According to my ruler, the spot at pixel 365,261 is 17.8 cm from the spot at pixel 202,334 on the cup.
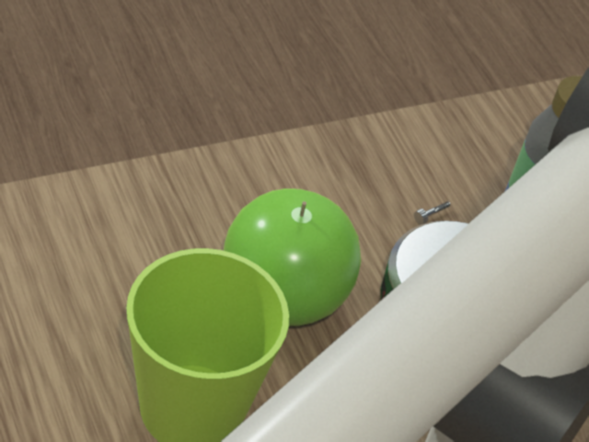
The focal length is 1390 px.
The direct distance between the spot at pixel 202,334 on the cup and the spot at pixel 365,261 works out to 17.8 cm.
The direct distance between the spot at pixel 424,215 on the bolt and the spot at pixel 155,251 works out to 22.5 cm.
